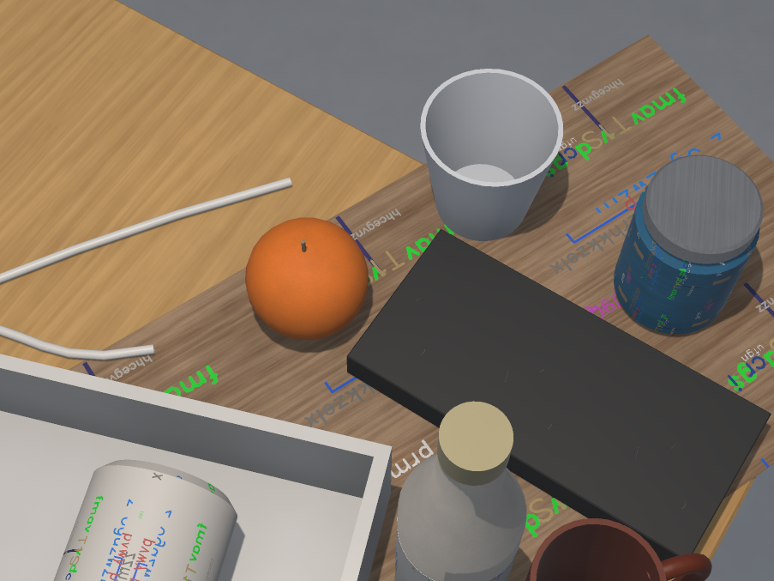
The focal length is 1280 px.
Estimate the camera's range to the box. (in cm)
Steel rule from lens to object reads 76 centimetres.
From what you told me, 76 centimetres.
